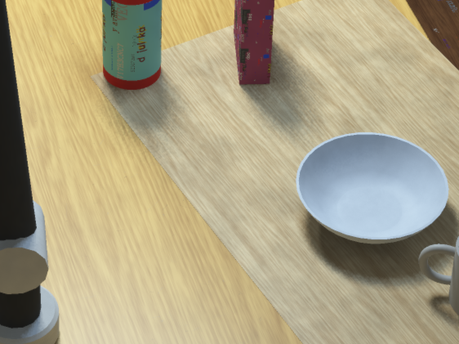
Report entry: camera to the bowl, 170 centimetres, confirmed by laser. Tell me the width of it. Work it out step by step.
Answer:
Distance from the camera = 170.0 cm (given)
Opposite edges: (296, 187), (447, 187)
Apparent size = 447 − 296 = 151 px
Focal length ≈ 2150 px
True size = distance from the camera × apparent size ÷ focal length = 170.0 × 151 ÷ 2150 = 11.9 cm
